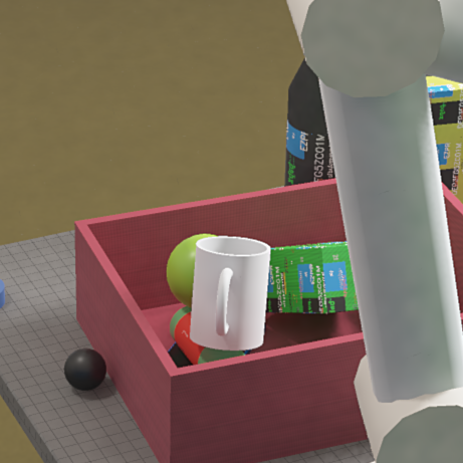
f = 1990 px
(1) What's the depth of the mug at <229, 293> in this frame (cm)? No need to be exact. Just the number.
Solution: 191
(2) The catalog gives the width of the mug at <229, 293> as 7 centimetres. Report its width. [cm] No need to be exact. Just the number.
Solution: 7
